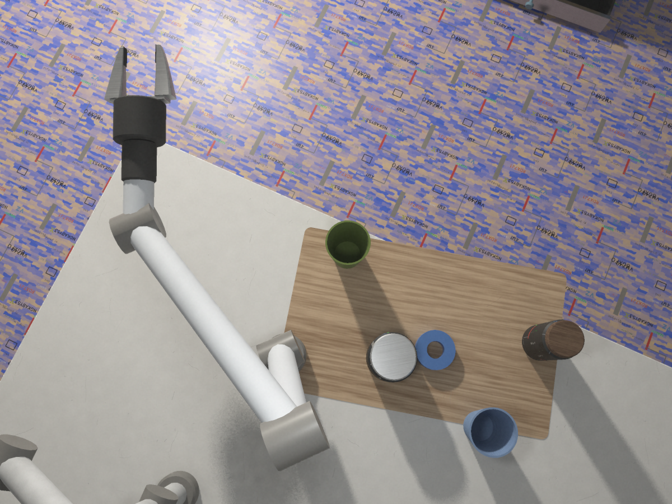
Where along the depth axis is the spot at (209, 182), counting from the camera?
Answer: The camera is separated from the spot at (209, 182) by 47.5 in.
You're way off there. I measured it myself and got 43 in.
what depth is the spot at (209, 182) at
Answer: The depth at the spot at (209, 182) is 43 in.
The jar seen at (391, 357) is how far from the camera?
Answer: The depth of the jar seen at (391, 357) is 37.2 in.
